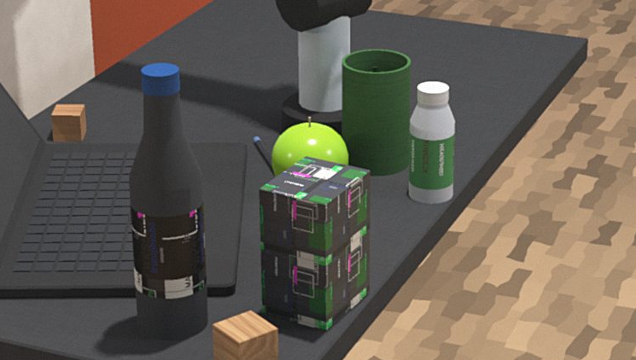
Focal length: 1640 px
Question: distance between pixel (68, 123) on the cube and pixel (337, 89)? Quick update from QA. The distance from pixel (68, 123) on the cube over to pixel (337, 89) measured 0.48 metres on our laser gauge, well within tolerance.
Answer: I'll go with the given 0.48 metres.

